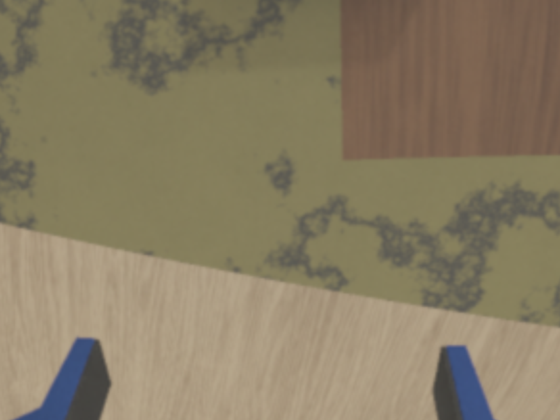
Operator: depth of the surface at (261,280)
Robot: 103.7 cm.
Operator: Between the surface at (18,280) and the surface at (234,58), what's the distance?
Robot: 94.5 cm.
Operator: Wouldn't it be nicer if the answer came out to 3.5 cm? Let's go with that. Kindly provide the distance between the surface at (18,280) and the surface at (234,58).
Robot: 94.5 cm.
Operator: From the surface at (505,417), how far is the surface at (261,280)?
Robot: 60.8 cm.
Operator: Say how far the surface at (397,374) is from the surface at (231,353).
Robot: 31.6 cm.
